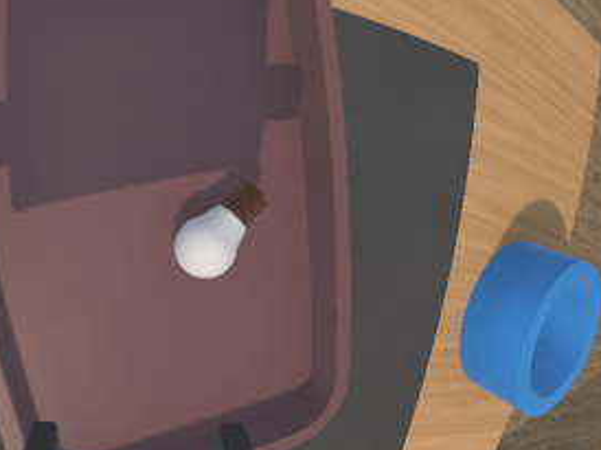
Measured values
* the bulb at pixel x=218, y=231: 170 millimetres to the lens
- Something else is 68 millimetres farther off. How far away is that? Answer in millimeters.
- 238 millimetres
